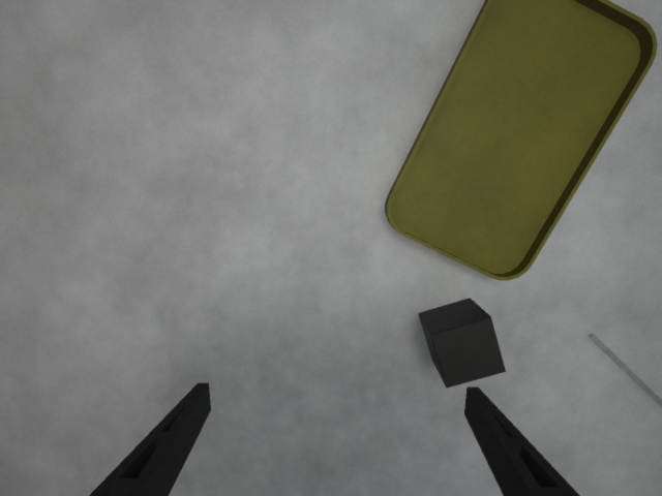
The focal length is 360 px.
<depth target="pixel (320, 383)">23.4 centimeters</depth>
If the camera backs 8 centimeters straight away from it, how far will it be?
31.4 centimeters.
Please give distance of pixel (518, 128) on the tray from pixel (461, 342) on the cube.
Approx. 12.2 centimeters.
